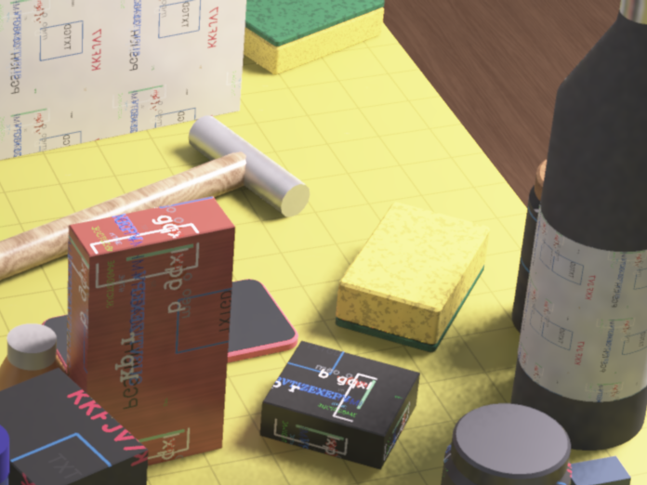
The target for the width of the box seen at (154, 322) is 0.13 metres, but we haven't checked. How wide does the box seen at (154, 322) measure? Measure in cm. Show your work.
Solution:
Distance ≈ 153.9 cm
Opposite edges: (67, 329), (228, 331)
Apparent size = √((228 - 67)² + (331 - 329)²) = 161 px
Focal length ≈ 2540 px
True size = distance × apparent size / focal length = 153.9 × 161 / 2540 = 9.8 cm
